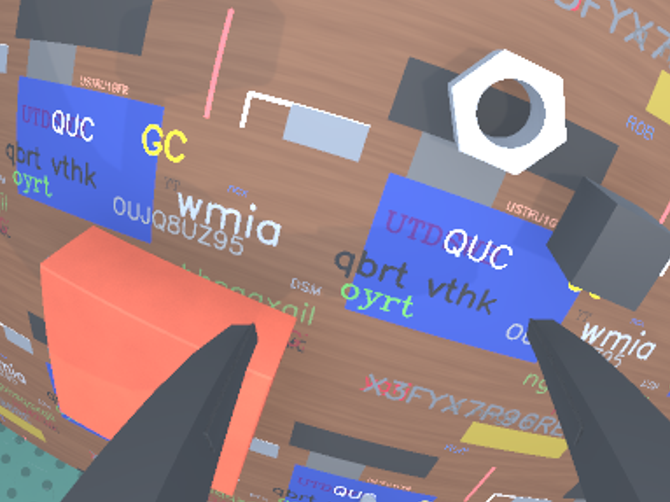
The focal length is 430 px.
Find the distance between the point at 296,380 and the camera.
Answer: 19 cm
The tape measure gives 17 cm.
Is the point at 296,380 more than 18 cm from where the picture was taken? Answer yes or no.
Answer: no
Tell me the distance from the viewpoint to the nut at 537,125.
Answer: 10 cm
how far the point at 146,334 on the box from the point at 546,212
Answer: 13 cm
